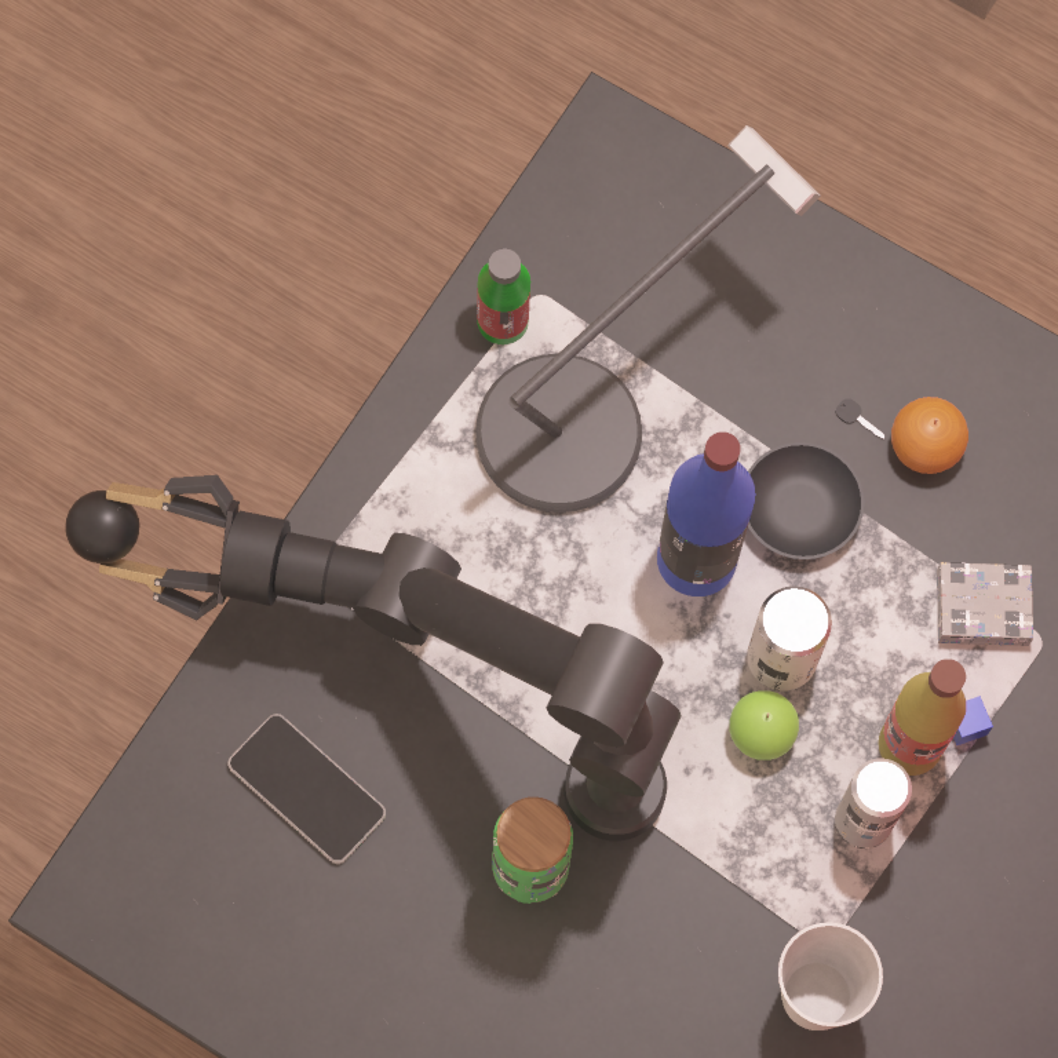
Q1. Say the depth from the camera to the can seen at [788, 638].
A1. 269 cm

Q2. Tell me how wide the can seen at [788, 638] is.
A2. 6 cm

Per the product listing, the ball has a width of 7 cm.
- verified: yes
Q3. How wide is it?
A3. 7 cm

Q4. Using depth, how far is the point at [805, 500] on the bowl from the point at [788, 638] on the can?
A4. 23 cm

